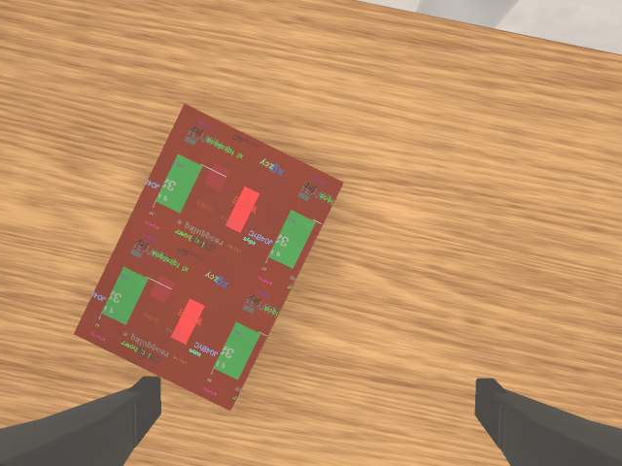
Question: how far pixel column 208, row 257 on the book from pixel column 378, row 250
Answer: Roughly 14 centimeters

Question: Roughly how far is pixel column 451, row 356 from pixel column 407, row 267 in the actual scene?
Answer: Roughly 8.5 centimeters

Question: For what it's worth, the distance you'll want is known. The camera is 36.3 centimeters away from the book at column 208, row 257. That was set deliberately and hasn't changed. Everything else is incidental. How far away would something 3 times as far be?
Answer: 108.9 centimeters

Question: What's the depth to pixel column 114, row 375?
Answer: Roughly 40.1 centimeters

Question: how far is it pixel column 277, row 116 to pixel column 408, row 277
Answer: Roughly 17.5 centimeters

